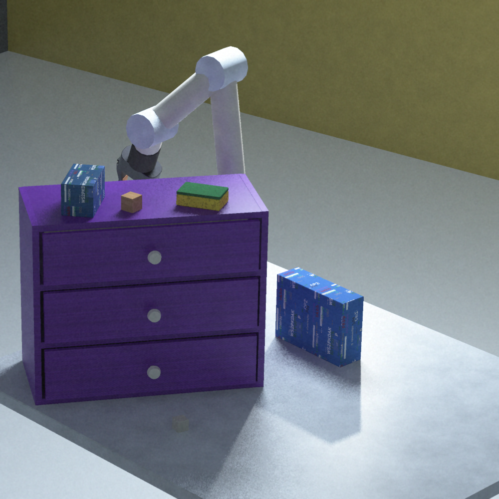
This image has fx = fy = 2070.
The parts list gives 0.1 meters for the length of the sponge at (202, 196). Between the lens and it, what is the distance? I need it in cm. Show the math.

Physical size ≈ 10.0 cm (from the question)
Edge pixels: (176, 192), (228, 199)
Apparent size = sqrt((228 - 176)^2 + (199 - 192)^2) = 52 px
Distance = focal length * physical size / apparent size = 2070 * 10.0 / 52 = 398.1 cm
